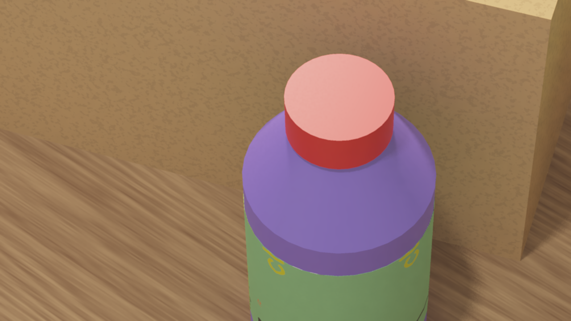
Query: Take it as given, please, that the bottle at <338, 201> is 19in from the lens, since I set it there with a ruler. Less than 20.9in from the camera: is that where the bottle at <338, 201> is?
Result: Yes.
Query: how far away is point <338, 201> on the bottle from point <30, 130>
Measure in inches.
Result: 5.4in.
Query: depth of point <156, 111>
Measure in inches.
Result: 22.2in.
